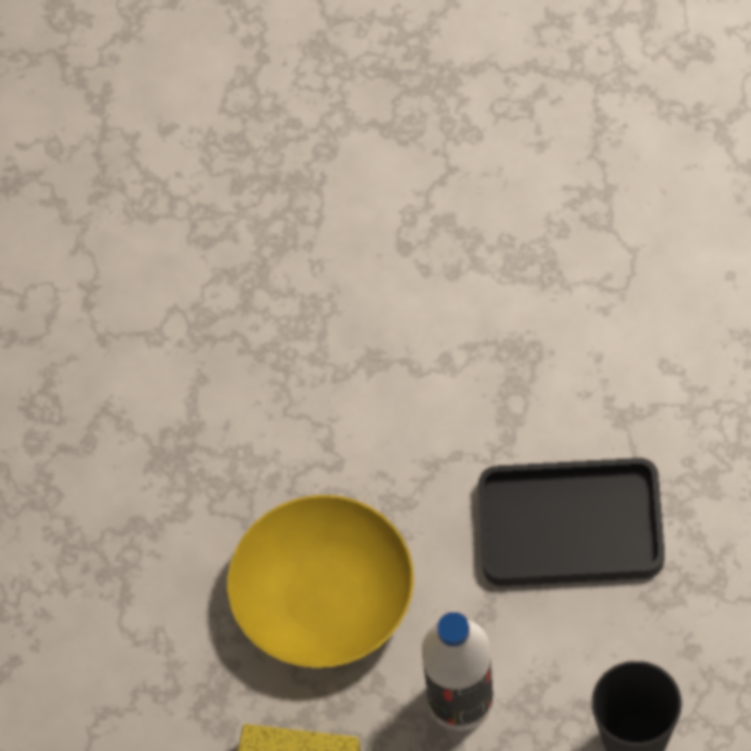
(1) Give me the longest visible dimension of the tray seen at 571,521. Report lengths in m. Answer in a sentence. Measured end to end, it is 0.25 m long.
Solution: Along its longest axis, the tray seen at 571,521 measures 0.25 m.
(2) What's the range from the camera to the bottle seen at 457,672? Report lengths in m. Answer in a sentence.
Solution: The bottle seen at 457,672 sits 4.02 m from the camera.
